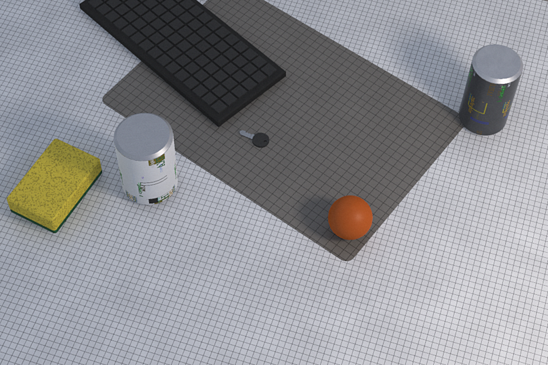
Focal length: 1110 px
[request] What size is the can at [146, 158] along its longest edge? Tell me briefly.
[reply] Approximately 0.12 m.
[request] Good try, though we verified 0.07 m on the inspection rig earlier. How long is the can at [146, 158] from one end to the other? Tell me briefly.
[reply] 0.07 m end to end.
